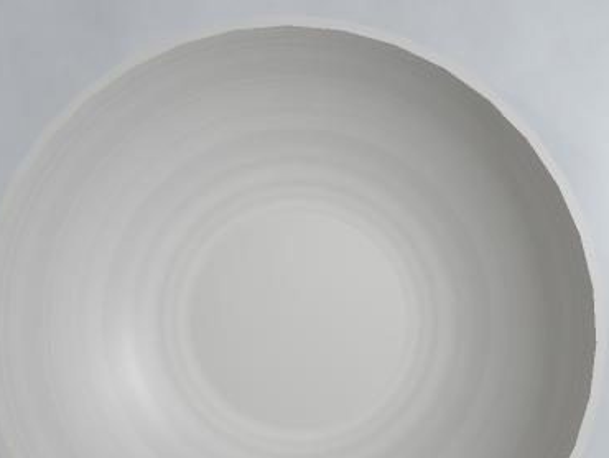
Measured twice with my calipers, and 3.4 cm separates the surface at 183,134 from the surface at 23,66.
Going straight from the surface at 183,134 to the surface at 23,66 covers 3.4 cm.
